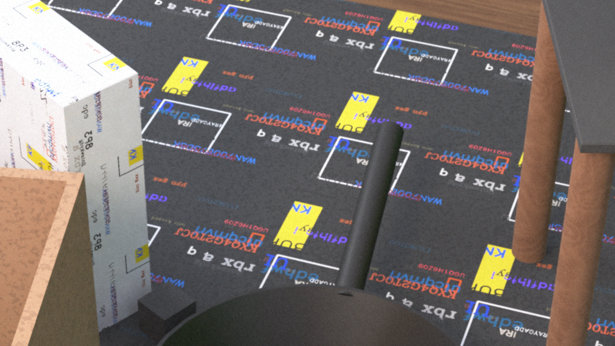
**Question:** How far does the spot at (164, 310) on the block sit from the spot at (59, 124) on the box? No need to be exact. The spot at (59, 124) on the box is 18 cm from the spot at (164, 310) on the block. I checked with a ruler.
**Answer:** 18 cm

